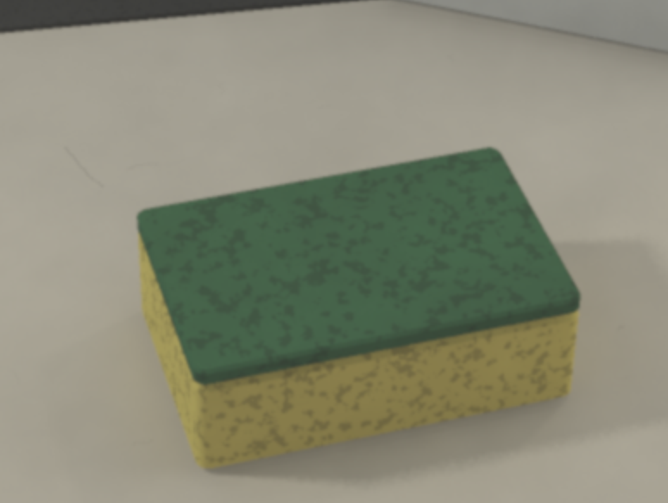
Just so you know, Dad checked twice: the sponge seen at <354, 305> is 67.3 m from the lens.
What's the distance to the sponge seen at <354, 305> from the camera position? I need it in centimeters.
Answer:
Roughly 67.3 centimeters. The 67.3 m figure must have the wrong number or unit.
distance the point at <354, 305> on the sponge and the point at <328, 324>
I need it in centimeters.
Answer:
About 1.1 centimeters.
